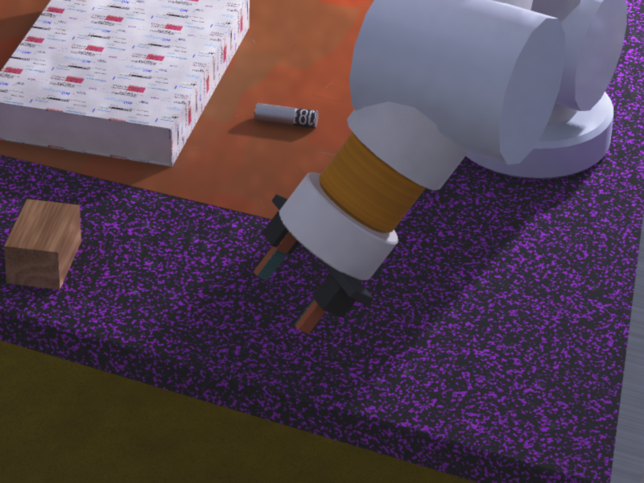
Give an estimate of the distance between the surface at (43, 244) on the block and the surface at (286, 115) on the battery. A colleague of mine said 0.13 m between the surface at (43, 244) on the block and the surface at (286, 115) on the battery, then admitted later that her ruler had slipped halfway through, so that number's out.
0.28 m or so.
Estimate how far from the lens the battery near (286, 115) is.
It's roughly 1.91 m from the lens.
